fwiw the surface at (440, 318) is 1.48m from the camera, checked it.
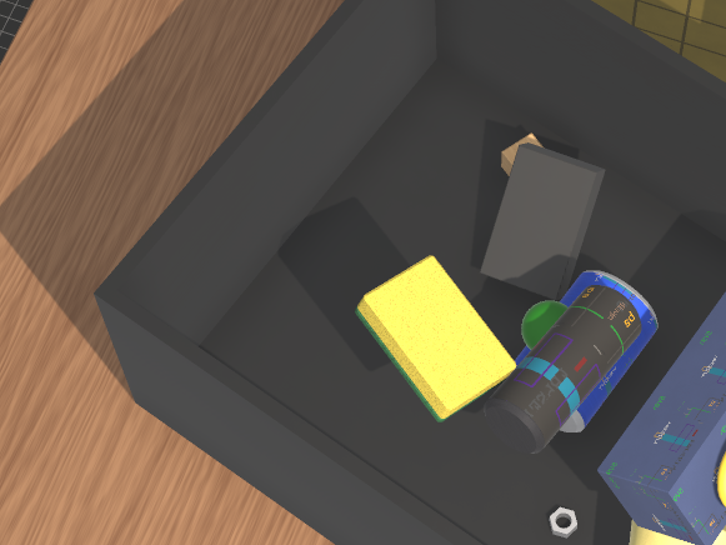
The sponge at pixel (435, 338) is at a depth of 1.47m.
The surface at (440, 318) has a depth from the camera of 1.48m.
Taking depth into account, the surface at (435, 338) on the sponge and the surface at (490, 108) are 0.31m apart.
